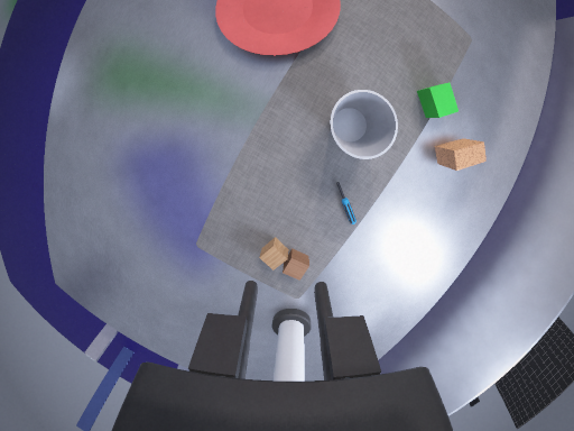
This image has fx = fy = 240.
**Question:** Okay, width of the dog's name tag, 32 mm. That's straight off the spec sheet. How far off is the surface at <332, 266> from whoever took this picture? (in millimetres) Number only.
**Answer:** 453

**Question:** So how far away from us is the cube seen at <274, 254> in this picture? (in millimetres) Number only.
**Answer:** 407

